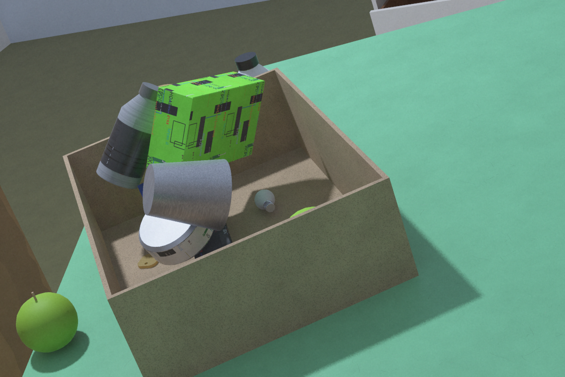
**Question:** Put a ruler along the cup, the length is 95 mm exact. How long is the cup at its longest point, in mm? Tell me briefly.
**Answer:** The longest visible dimension of the cup is 95 mm.

